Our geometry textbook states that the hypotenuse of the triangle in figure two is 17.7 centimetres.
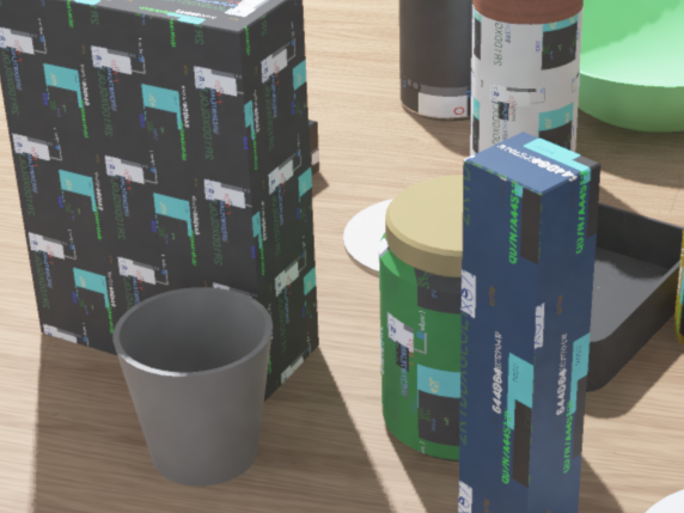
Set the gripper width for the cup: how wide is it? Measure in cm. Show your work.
Distance from the camera ~ 74.1 cm
Opposite edges: (125, 377), (263, 393)
Span in pixels = sqrt((263 - 125)**2 + (393 - 377)**2) = 139 px
Focal length ~ 1520 px
Actual span = distance from the camera * span in pixels / focal length = 74.1 * 139 / 1520 = 6.8 cm
